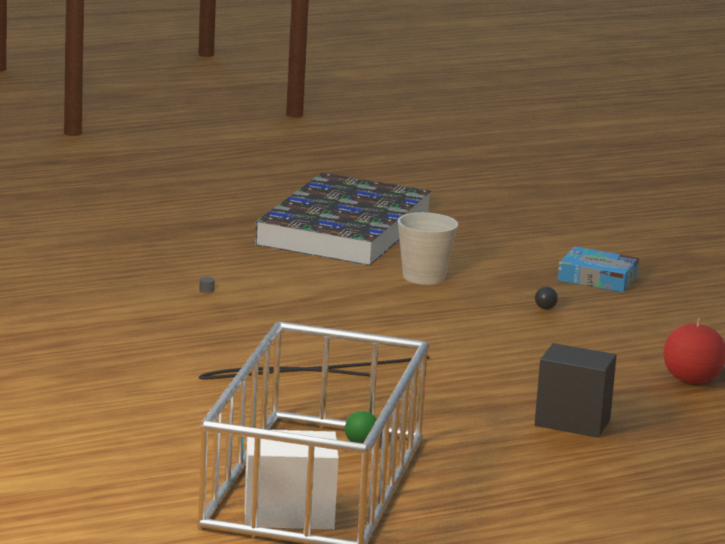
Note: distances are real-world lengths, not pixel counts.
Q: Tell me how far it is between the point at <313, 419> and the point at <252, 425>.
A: Approx. 11 cm.
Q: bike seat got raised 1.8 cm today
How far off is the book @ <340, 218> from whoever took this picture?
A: Approx. 338 cm.
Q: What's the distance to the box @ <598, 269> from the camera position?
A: Approx. 327 cm.
